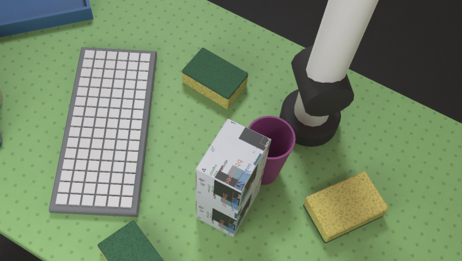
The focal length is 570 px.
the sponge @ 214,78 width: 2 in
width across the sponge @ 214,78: 2 in.
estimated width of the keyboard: 3.8 in.
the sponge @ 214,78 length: 2.9 in.
